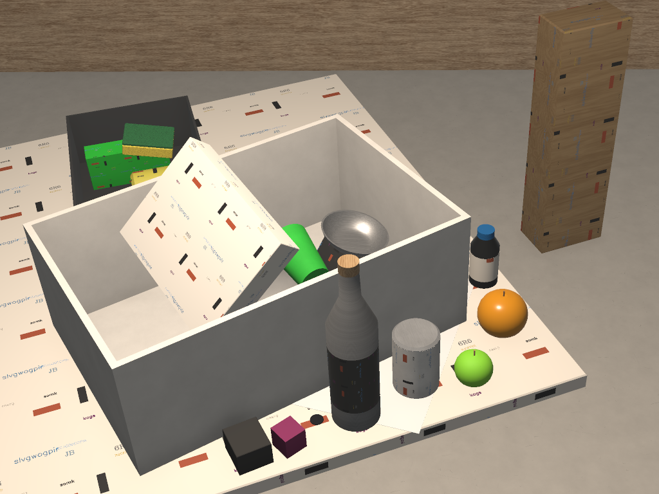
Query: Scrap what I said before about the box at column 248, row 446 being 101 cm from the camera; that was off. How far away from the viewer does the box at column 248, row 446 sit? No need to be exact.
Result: I'd estimate 141 cm.
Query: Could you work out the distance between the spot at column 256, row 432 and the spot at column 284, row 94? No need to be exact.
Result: Close to 110 cm.
